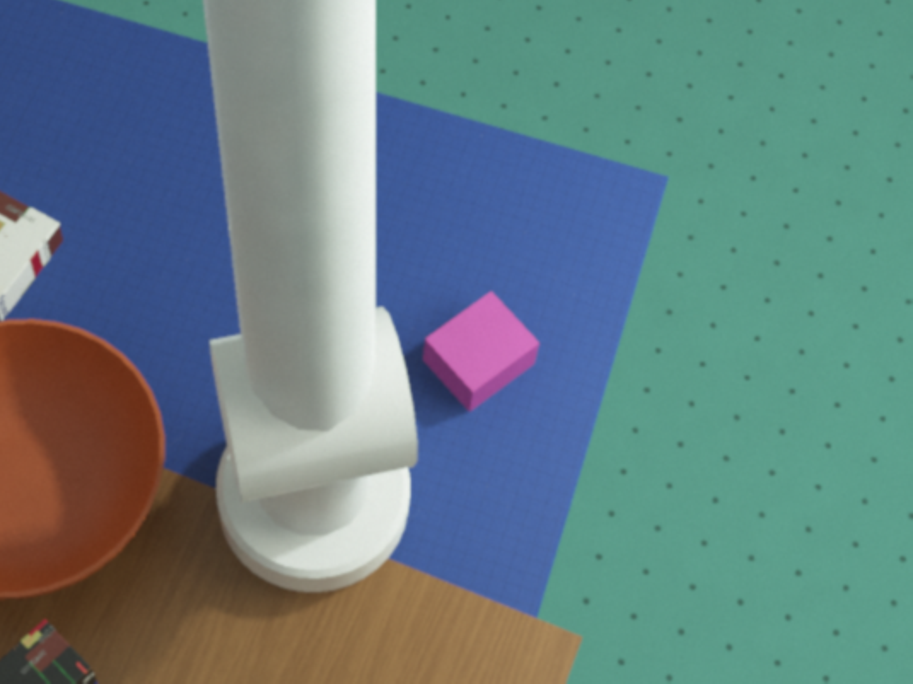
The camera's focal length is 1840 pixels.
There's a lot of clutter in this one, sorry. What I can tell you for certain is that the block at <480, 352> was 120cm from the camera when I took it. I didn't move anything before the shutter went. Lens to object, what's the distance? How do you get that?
Depth ≈ 120.0 cm, as given
No estimate is needed, so the answer is 120.0 cm.
